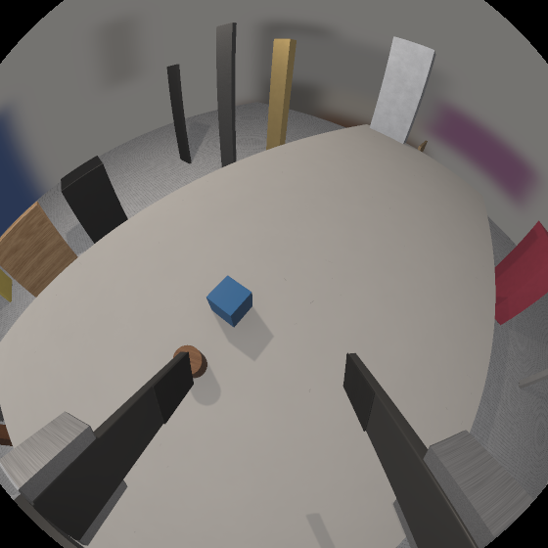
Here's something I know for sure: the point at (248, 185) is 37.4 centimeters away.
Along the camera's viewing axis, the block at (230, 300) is 20.7 centimeters out.
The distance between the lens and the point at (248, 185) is 37.4 centimeters.
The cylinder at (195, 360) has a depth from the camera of 18 centimeters.
